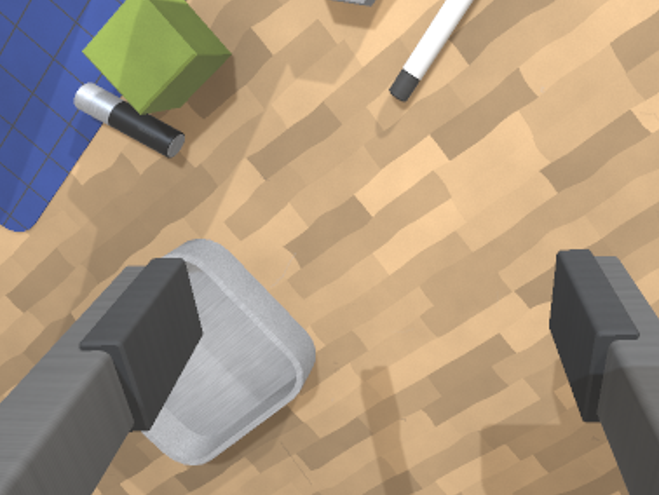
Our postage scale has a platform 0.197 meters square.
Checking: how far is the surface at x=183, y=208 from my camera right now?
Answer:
0.293 meters.
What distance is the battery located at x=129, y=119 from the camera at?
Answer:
0.267 meters.
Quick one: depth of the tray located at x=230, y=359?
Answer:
0.316 meters.
